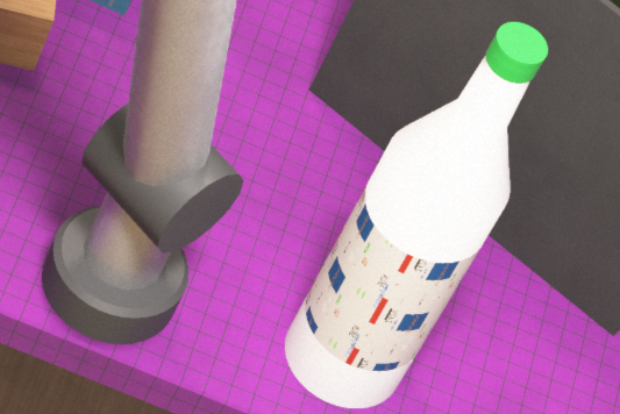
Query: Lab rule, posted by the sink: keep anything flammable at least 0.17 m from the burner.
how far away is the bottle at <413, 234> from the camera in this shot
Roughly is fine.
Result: 1.7 m
